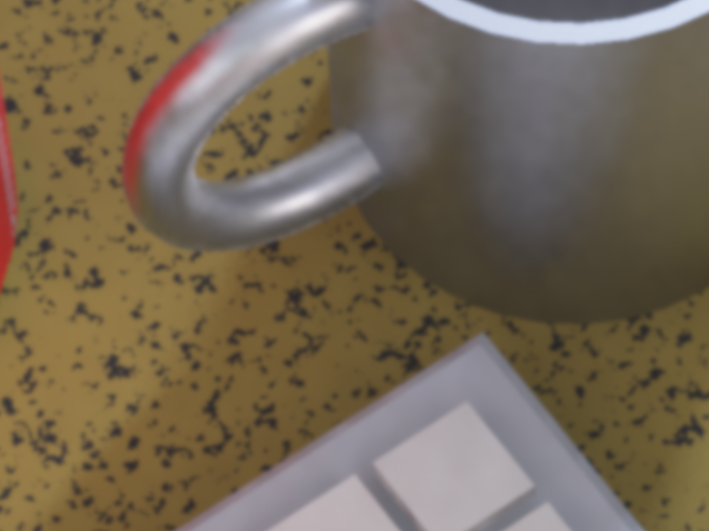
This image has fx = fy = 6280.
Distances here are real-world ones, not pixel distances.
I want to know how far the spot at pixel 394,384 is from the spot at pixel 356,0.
7.3 cm

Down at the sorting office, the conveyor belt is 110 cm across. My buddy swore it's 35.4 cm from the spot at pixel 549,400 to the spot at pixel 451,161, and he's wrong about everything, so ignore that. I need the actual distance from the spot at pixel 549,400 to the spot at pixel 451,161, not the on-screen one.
4.6 cm

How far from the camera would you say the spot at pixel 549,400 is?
88.8 cm

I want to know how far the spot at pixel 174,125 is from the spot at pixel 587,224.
6.4 cm

